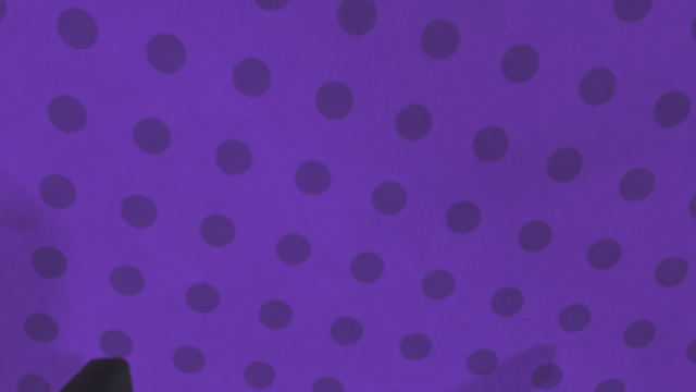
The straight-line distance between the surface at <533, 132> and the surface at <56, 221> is 8.3 cm.
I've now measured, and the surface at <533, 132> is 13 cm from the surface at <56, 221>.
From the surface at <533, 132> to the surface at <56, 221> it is 13 cm.
